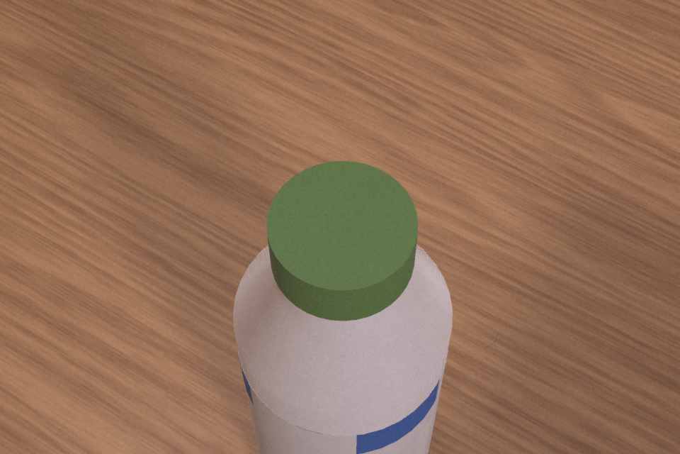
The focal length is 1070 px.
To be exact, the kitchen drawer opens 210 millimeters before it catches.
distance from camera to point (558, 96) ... 386 millimeters
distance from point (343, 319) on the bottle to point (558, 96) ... 200 millimeters
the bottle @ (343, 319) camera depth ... 214 millimeters
